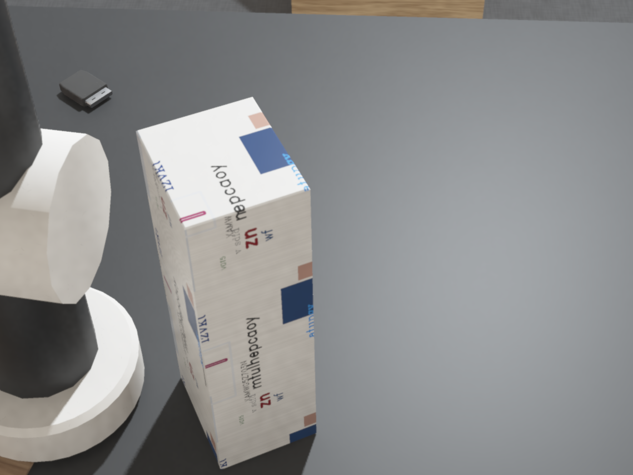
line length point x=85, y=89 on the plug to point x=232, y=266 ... 16.3 in
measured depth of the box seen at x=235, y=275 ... 21.1 in
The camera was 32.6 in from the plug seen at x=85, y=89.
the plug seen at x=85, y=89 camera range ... 32.6 in
